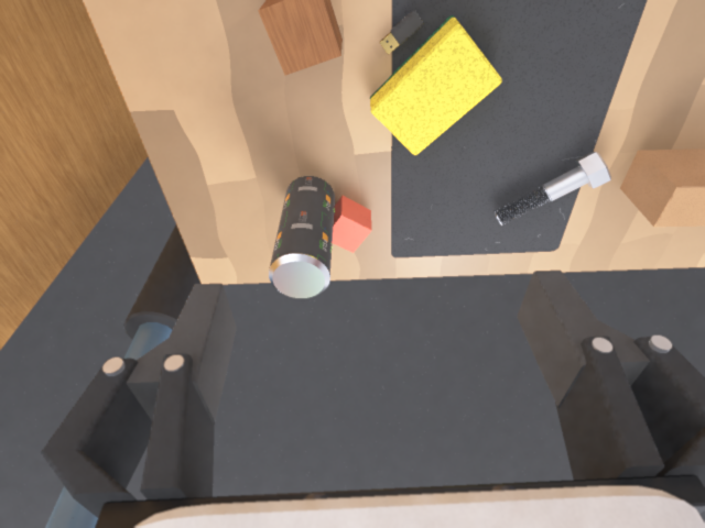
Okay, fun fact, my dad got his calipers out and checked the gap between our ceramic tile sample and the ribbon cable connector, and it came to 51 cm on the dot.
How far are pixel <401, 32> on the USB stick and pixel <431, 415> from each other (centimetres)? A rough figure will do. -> ~233 cm
